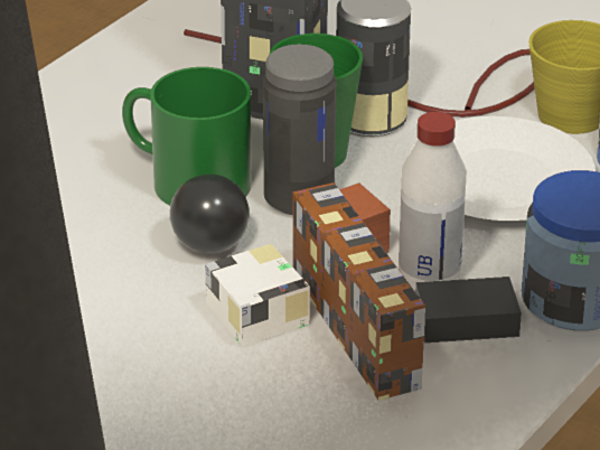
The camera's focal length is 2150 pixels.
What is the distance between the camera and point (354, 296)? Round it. 5 ft.
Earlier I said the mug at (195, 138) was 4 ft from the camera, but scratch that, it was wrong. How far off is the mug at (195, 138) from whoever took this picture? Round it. 6 ft.
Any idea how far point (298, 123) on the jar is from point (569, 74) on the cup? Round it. 1 ft.
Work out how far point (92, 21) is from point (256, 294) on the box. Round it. 6 ft.
